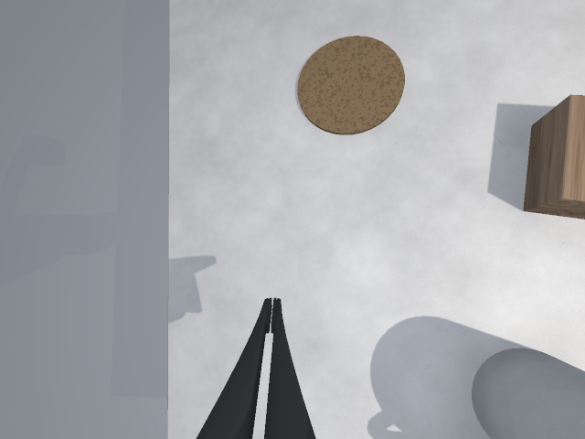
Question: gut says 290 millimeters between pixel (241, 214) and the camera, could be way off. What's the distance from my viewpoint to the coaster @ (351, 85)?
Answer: approximately 278 millimeters

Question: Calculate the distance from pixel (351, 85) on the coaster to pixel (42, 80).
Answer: approximately 2142 millimeters

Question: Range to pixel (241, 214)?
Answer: approximately 287 millimeters

